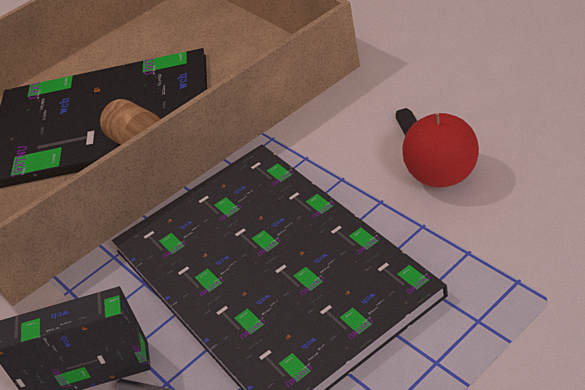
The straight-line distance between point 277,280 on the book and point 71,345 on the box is 15.9 cm.
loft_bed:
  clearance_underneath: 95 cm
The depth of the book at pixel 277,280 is 65.9 cm.
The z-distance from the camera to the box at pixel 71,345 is 60.2 cm.
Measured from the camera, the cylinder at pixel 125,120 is 77.1 cm away.
